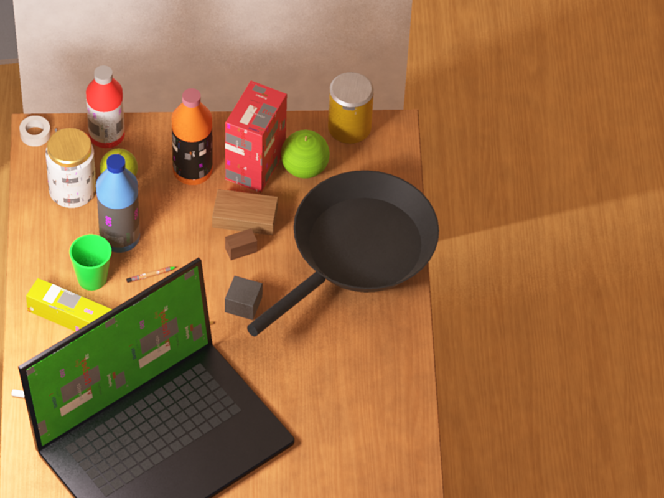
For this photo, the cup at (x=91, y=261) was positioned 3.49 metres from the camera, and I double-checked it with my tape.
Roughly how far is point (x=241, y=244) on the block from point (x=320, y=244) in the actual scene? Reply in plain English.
Straight line: 0.1 metres.
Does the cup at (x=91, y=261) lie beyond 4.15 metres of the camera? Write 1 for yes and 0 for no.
0
